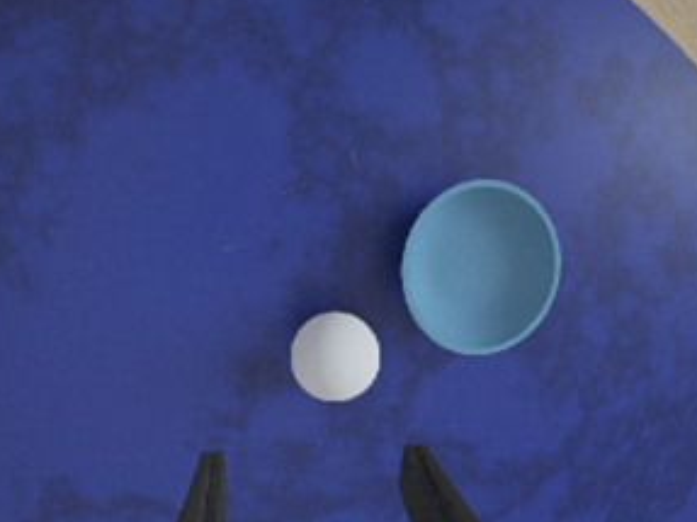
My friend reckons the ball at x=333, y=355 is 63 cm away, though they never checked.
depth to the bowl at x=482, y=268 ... 25 cm.
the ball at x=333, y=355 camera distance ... 21 cm.
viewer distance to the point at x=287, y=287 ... 24 cm.
